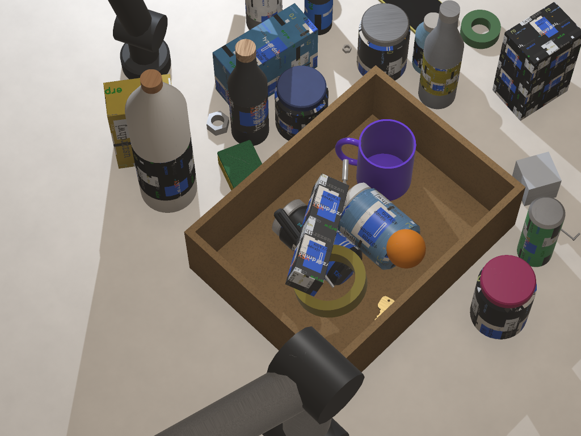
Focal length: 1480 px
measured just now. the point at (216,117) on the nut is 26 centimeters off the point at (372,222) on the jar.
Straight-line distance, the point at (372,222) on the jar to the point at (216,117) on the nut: 26 centimeters.
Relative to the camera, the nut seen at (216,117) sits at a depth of 180 centimeters.
